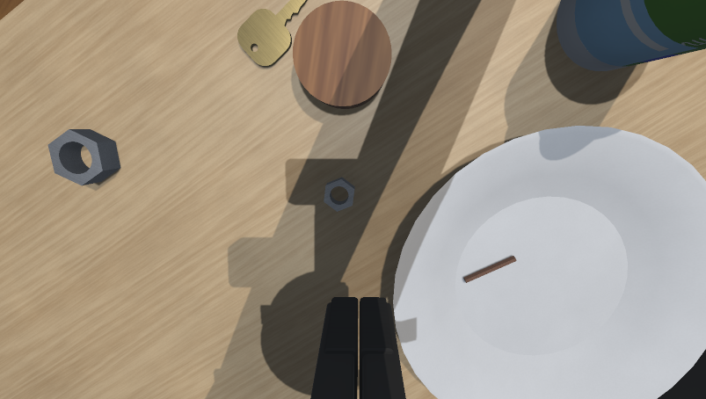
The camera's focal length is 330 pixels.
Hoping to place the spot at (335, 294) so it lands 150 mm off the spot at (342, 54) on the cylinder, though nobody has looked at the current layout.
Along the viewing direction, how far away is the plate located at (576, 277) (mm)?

192

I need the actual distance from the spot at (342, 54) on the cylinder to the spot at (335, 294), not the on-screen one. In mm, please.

136

